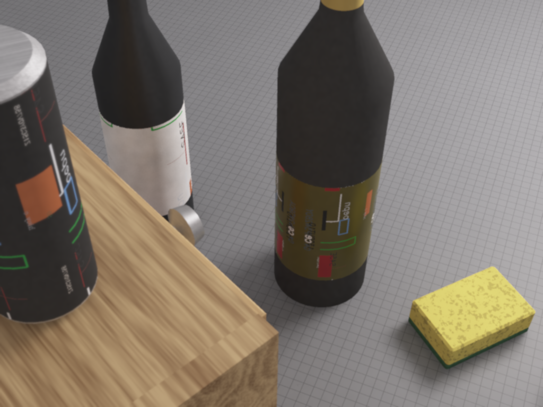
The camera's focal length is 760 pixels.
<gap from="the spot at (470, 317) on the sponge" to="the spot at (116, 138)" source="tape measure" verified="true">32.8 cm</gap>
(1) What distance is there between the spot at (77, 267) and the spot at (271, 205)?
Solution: 43.5 cm
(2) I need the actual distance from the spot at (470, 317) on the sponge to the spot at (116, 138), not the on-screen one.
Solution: 32.8 cm
